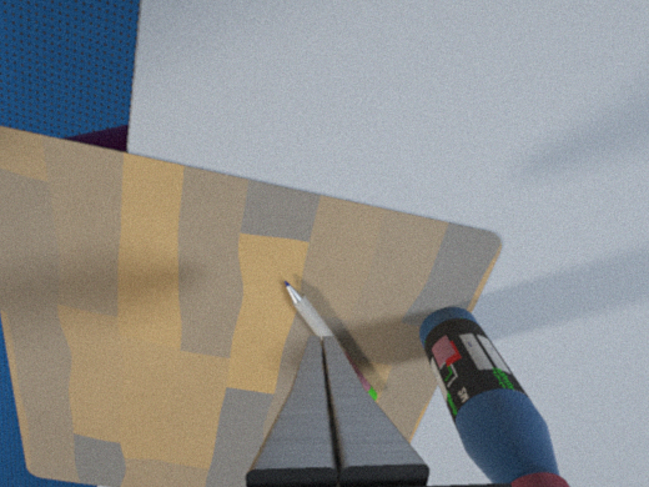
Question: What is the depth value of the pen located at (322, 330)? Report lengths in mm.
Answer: 270 millimetres

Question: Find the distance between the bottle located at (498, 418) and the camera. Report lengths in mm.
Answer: 185 millimetres

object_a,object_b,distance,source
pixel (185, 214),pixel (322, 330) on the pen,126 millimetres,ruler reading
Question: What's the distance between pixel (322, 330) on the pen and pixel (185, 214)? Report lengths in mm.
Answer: 126 millimetres

